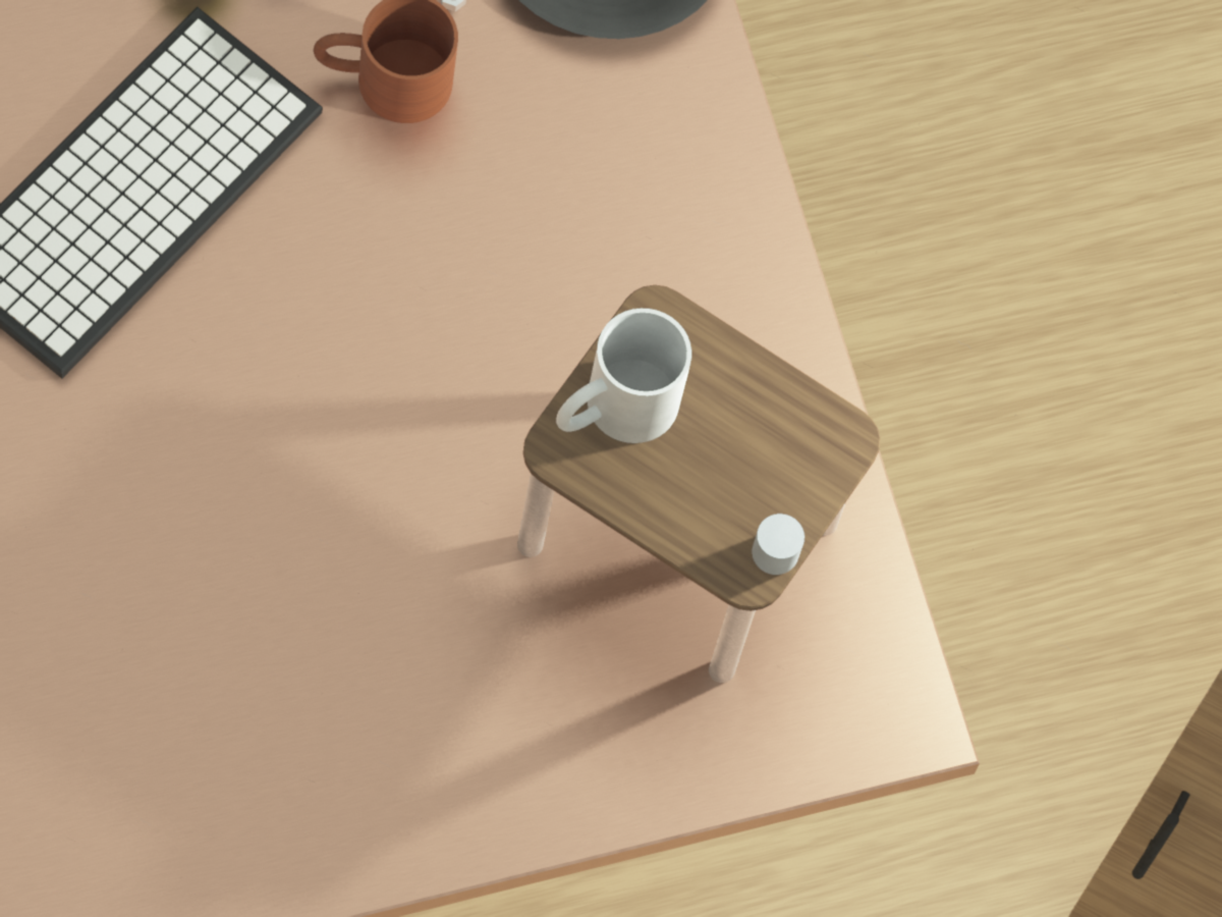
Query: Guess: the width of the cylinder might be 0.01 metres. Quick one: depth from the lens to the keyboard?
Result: 3.71 metres.
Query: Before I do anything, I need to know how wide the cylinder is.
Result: 0.03 metres.
